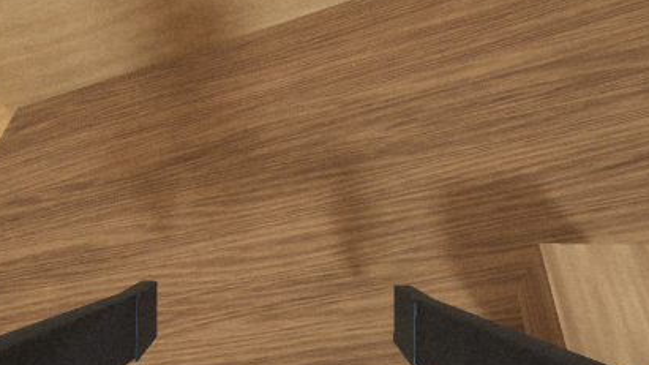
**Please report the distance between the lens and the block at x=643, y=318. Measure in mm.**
137 mm

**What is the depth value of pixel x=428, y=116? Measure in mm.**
268 mm

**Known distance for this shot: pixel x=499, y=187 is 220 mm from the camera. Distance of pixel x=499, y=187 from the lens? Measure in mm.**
220 mm

